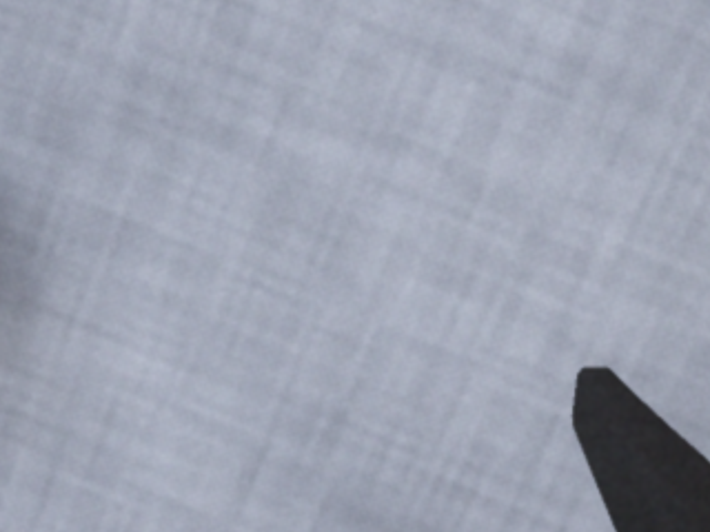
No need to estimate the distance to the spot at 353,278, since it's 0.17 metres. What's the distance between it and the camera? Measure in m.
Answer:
0.17 meters.
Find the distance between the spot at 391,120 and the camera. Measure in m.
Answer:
Approx. 0.165 meters.
